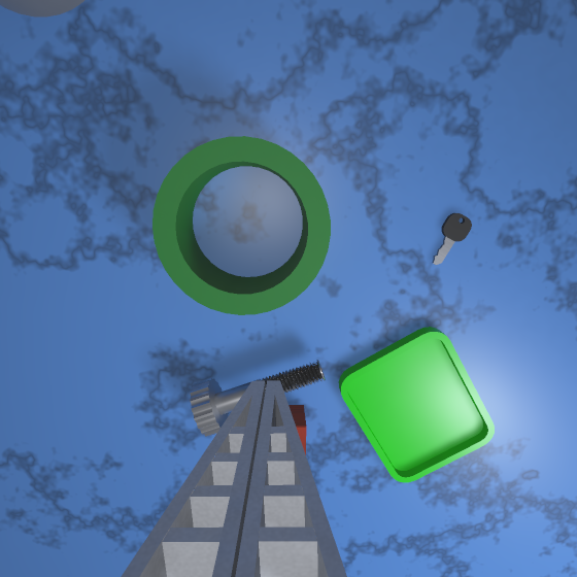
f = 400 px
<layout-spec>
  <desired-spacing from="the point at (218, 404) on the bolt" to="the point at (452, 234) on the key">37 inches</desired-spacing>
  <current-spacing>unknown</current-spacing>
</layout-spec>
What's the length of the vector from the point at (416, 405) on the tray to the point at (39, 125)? 13 inches
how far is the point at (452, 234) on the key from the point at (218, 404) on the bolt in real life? 8 inches
